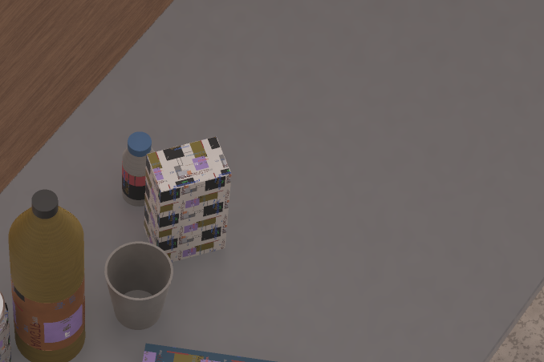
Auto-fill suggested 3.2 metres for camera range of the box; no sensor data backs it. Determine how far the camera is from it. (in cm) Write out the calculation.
Physical size ≈ 10.3 cm
Endpoints: (145, 197), (229, 200)
Size in the image = √((229 - 145)² + (200 - 197)²) = 84 px
Focal length ≈ 2240 px
Depth = focal length · physical size / size in the image = 2240 · 10.3 / 84 = 274.7 cm
